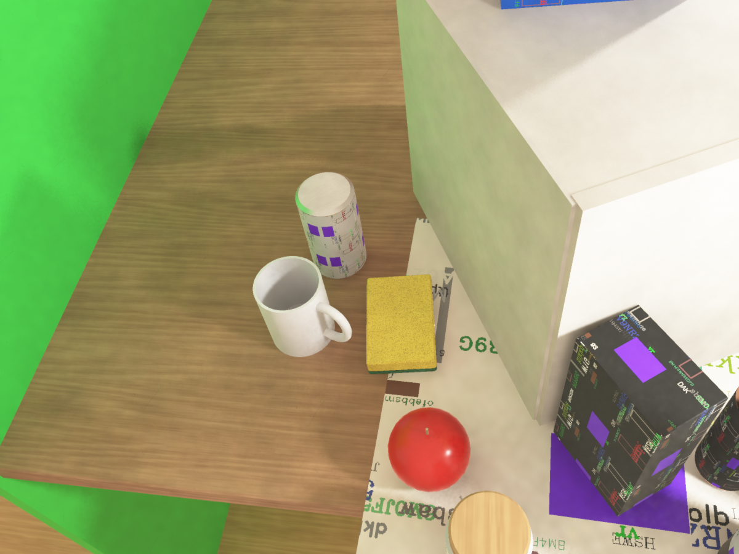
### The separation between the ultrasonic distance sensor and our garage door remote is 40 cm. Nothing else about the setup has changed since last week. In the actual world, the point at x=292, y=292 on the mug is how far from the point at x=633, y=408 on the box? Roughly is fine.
41 cm

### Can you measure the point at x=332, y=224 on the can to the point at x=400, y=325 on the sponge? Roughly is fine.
13 cm

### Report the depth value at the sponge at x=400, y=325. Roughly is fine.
76 cm

